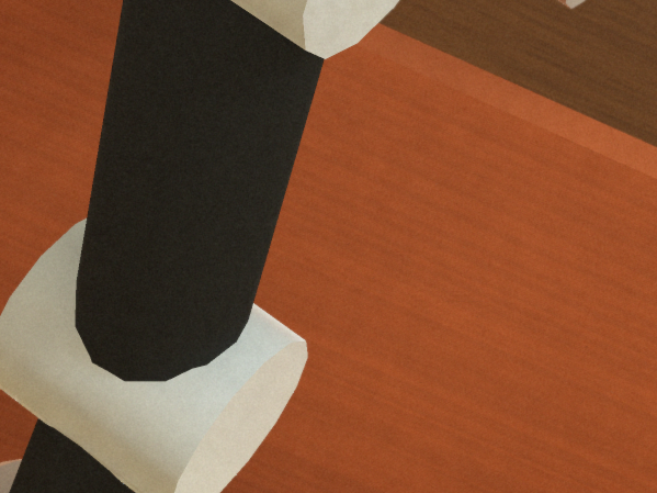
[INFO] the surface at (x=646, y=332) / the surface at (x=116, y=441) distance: 0.183 m
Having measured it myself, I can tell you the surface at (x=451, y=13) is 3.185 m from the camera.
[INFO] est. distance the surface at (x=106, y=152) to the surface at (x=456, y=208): 0.173 m
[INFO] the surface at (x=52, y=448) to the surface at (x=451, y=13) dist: 2.772 m
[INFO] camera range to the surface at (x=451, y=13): 3.185 m
